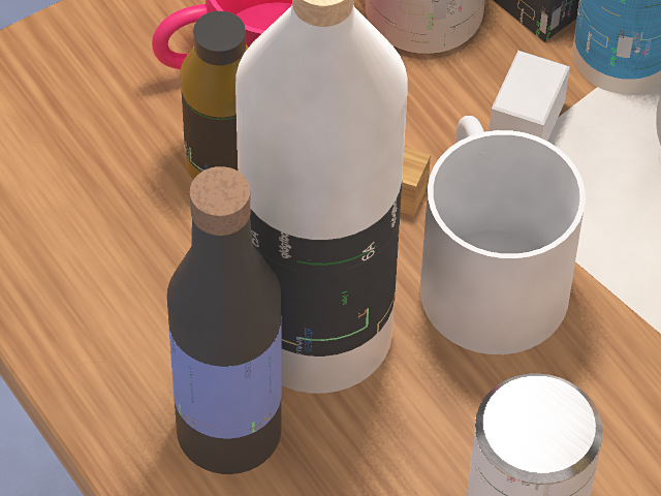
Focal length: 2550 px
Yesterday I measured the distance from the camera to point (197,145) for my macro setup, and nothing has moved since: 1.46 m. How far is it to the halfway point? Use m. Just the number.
0.73
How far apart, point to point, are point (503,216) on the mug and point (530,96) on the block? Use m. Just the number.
0.08
